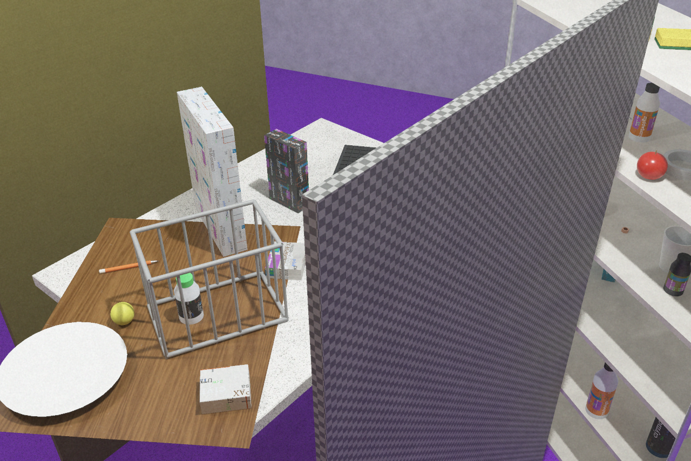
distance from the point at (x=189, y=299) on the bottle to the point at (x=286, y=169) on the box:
40.5 cm.
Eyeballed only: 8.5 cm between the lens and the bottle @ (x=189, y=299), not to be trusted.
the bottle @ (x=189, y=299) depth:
130.8 cm.
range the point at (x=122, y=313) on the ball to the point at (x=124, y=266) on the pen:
17.6 cm.
